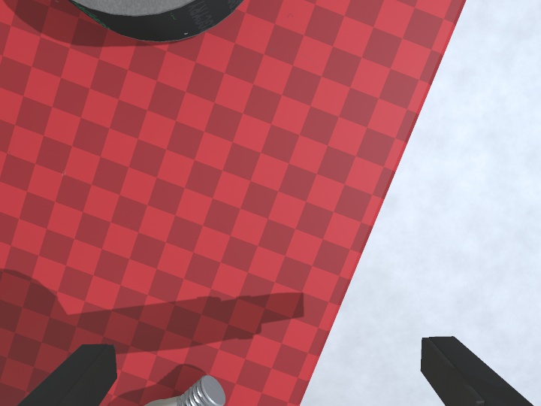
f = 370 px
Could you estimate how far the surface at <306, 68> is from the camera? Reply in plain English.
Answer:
Looks like 0.148 metres.
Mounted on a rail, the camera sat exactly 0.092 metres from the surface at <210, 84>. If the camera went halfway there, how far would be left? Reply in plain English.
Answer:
That would be 0.046 metres.
